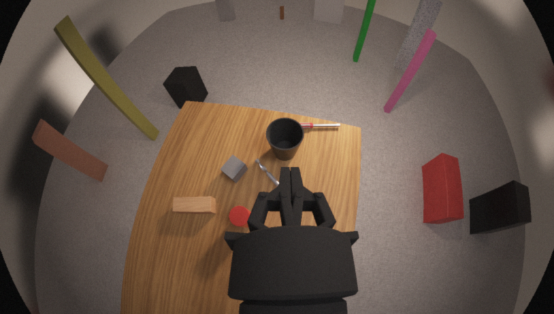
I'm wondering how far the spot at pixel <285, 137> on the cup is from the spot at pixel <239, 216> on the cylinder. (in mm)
Around 225 mm.

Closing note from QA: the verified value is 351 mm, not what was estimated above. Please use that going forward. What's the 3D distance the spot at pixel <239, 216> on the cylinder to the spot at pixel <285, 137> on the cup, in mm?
351 mm.

